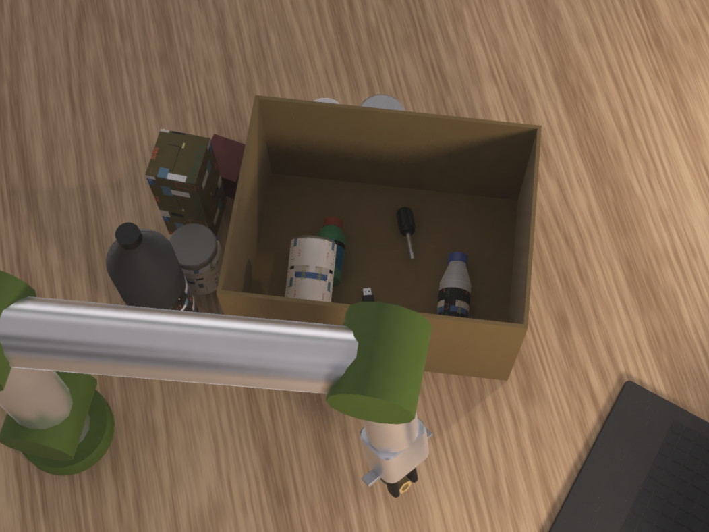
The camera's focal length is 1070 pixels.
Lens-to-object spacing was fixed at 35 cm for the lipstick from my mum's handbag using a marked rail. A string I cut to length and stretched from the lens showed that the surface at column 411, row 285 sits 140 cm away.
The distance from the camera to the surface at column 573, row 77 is 153 cm.
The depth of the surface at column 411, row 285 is 140 cm.
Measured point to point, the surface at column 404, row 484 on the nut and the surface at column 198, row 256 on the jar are 38 cm apart.
